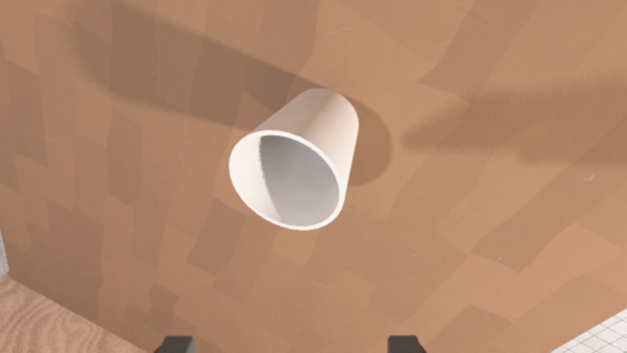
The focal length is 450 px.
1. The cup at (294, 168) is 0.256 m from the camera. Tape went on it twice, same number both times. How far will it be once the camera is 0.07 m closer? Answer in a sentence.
That comes to 0.186 m.
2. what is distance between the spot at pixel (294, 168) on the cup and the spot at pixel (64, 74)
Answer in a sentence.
I get 0.18 m.
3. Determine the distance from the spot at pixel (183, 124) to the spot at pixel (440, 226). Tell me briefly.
Straight line: 0.179 m.
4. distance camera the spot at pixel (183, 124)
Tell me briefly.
Depth: 0.298 m.
